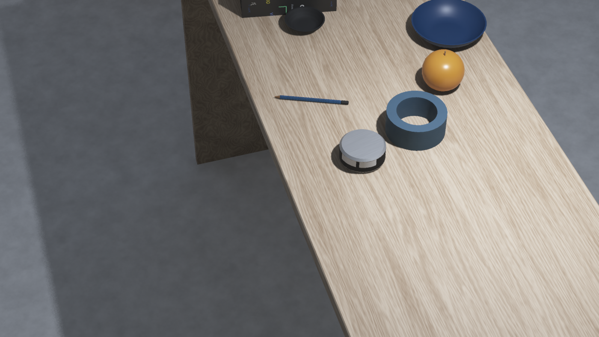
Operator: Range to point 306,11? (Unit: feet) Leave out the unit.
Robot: 8
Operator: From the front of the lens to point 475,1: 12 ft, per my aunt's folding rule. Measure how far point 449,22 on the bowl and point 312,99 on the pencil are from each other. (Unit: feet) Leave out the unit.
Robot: 1.2
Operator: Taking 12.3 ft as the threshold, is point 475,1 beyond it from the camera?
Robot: nope
